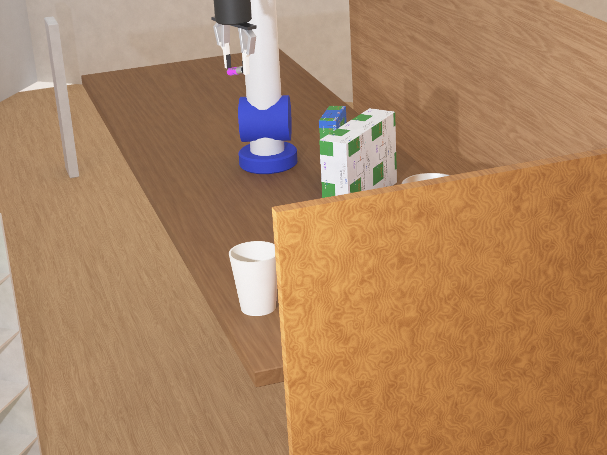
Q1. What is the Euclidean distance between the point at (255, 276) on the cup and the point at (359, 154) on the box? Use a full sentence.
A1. The Euclidean distance from the point at (255, 276) on the cup to the point at (359, 154) on the box measures 0.5 m.

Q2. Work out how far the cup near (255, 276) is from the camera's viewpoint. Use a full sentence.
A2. The camera sees the cup near (255, 276) at a depth of 2.09 m.

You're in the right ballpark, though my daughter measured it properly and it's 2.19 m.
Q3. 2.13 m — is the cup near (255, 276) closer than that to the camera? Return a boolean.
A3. false

